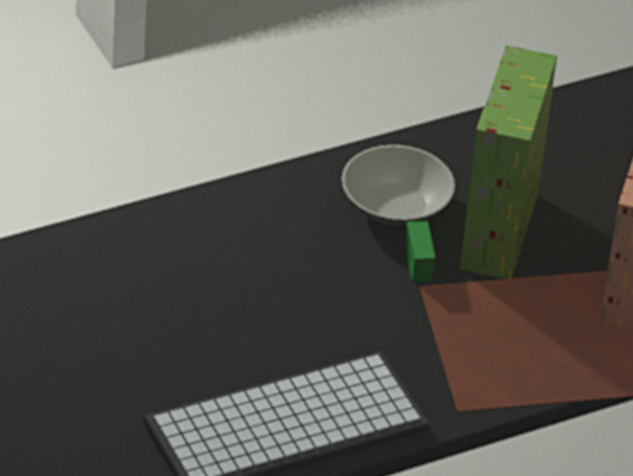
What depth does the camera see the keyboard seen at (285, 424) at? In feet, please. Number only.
13.7
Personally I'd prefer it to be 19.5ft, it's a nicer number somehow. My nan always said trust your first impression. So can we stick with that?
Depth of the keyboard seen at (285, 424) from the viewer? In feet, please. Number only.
13.7
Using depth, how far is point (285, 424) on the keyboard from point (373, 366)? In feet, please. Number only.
0.5
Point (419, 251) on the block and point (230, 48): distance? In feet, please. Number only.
4.8
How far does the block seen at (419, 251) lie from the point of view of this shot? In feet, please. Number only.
14.4
